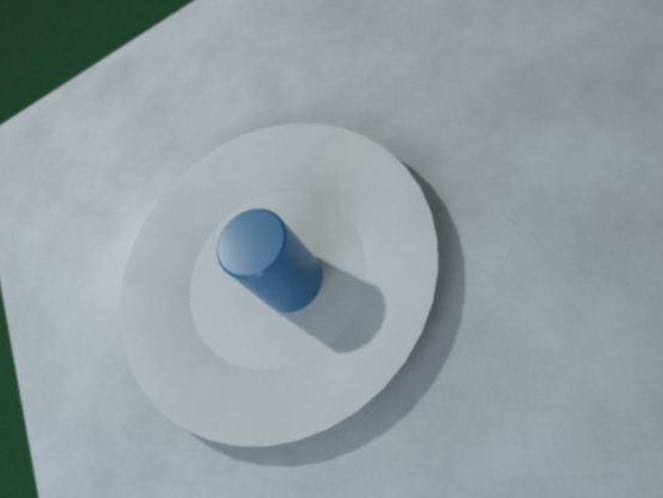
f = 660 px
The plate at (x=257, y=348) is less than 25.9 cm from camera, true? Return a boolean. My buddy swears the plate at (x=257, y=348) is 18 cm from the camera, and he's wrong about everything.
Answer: false
